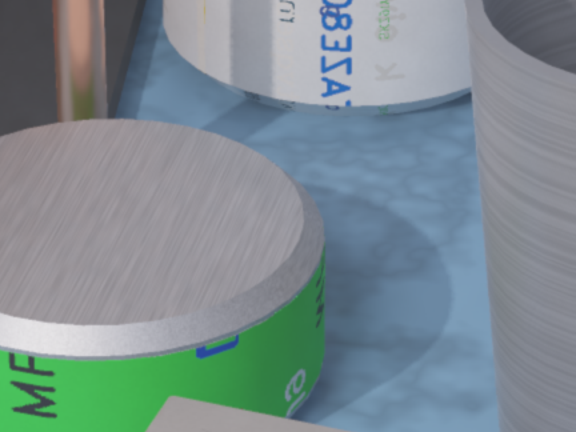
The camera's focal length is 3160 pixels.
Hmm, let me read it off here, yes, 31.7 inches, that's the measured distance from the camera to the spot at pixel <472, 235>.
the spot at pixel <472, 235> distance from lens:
31.7 inches
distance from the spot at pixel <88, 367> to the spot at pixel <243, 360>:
1.4 inches
